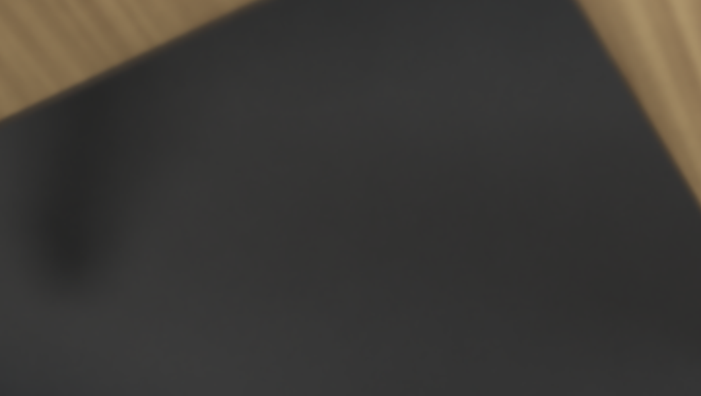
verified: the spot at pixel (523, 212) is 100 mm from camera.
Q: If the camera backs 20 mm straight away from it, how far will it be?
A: 120 mm
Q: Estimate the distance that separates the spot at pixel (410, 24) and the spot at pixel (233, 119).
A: 16 mm
